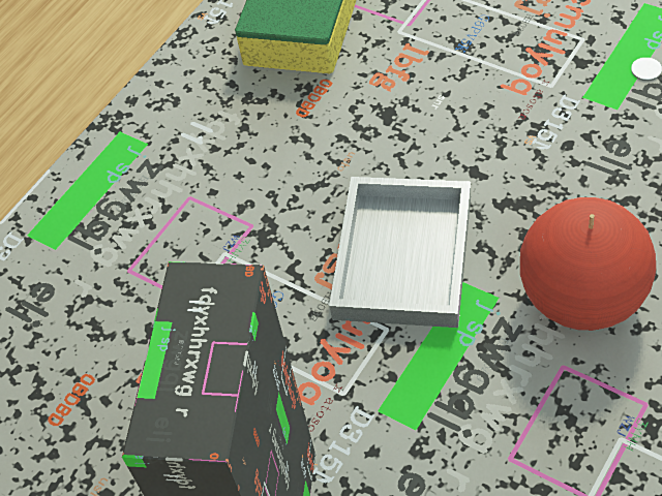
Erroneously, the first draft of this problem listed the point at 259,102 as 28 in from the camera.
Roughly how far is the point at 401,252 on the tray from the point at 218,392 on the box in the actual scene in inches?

11

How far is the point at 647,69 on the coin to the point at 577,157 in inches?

3.5

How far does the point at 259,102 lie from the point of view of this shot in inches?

33

